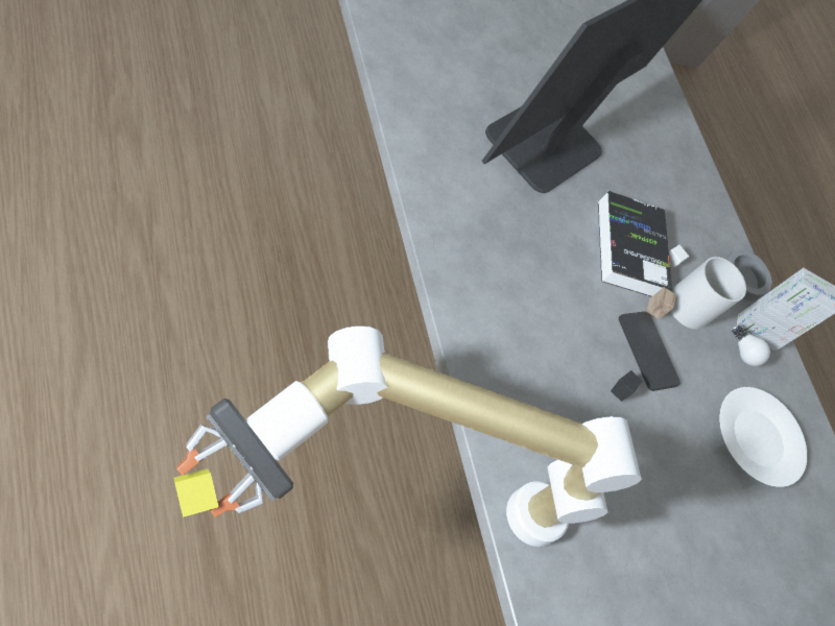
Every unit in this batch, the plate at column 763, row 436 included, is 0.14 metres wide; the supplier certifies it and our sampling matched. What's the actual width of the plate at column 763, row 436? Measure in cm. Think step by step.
Real size ≈ 14.0 cm (given)
So the width is 14.0 cm.
